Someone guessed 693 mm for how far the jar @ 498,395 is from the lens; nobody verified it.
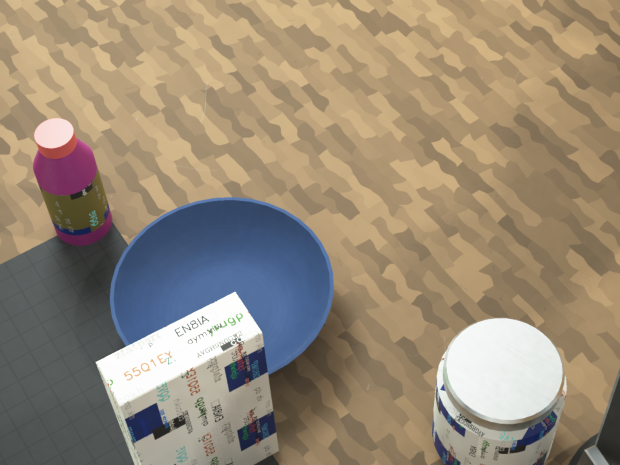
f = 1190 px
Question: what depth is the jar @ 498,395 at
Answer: 788 mm

